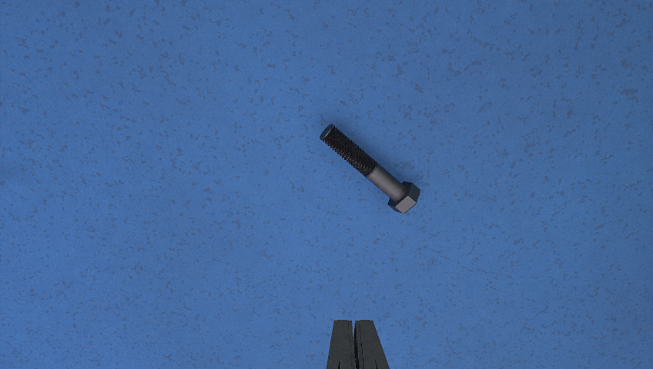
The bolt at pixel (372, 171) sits 22.3 cm from the camera.
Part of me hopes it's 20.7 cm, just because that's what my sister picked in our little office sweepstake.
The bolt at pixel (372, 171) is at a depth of 22.3 cm.
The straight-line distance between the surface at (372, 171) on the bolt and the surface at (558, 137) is 9.6 cm.
